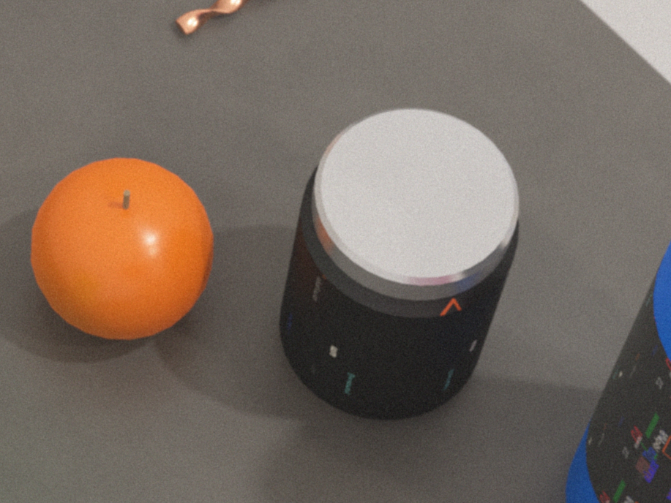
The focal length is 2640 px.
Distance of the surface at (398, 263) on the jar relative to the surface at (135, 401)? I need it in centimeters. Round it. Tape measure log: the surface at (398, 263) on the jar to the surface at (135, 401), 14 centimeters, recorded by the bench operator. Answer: 14 centimeters
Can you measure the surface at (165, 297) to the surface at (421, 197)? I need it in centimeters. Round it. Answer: approximately 11 centimeters
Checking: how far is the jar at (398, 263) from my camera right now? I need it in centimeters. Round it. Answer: approximately 91 centimeters
